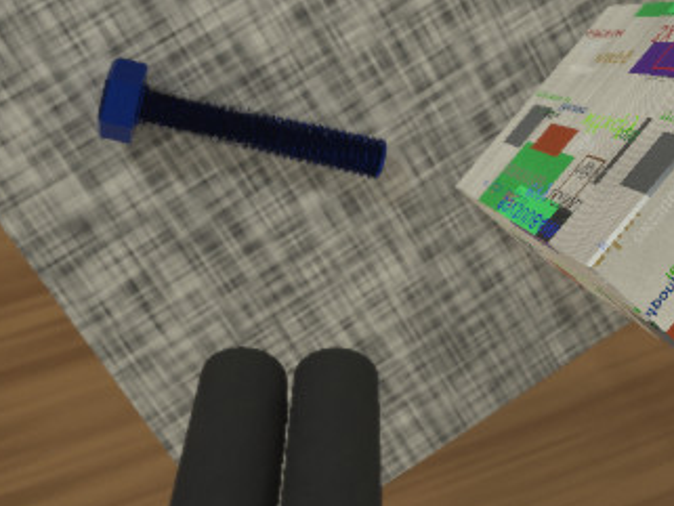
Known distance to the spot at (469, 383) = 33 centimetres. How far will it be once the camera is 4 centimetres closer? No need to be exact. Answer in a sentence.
That comes to 29 centimetres.
